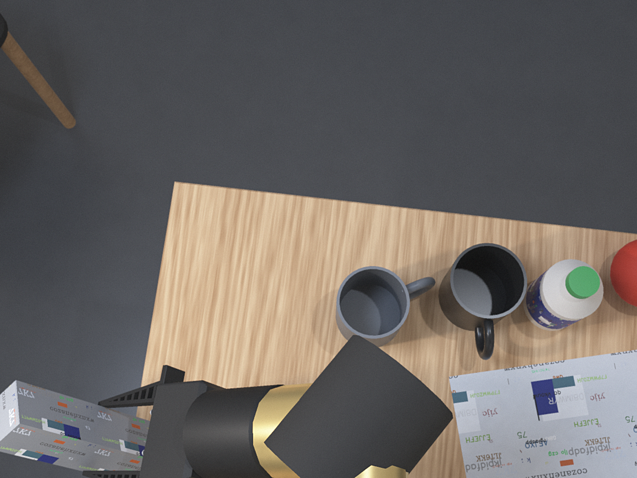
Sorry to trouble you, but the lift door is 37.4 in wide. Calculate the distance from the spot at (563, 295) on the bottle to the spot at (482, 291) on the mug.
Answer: 4.9 in
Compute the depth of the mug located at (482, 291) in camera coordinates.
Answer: 38.6 in
